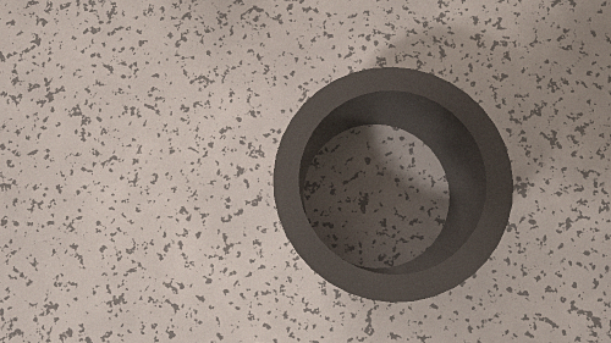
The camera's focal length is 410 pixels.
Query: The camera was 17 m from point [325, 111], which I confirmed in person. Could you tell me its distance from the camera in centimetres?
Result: I think there's been a mix-up: it looks like 17.1 cm, not 17 m.
